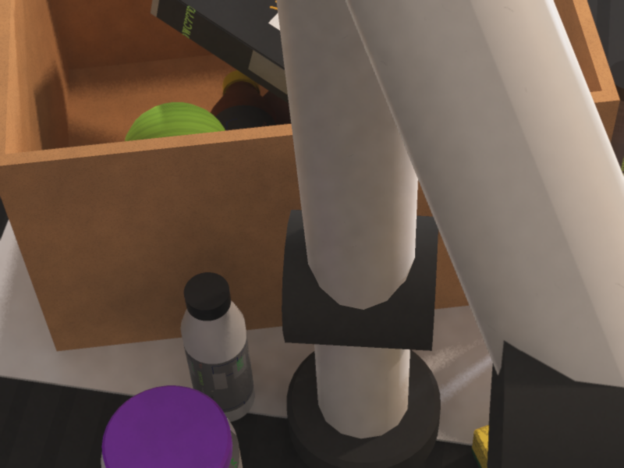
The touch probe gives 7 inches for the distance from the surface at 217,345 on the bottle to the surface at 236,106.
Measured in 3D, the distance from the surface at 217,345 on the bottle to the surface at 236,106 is 7 inches.
